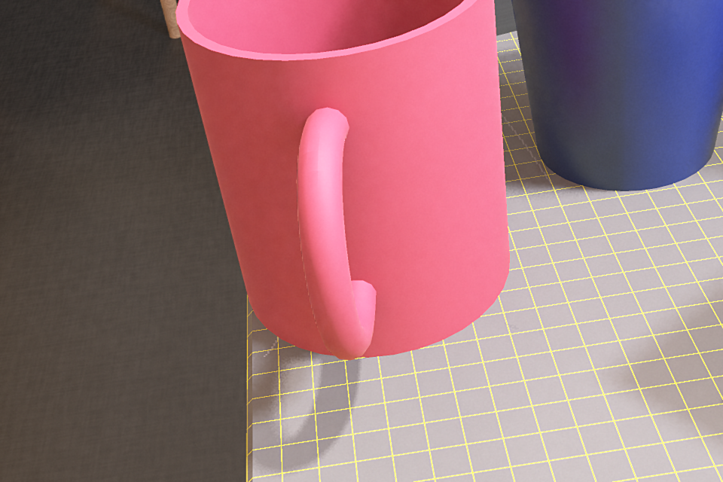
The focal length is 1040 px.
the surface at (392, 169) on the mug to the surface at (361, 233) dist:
2 cm
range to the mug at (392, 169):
25 cm
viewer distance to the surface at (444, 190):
26 cm
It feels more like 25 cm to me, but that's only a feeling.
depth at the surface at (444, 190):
26 cm
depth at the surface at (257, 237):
28 cm
